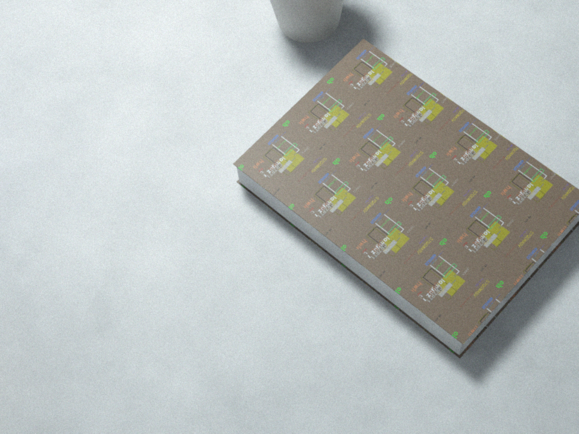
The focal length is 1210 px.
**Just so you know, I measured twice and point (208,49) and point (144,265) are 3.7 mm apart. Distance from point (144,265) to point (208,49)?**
It looks closer to 221 mm, so I'd double-check that 3.7 mm.

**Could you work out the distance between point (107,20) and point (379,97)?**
approx. 274 mm

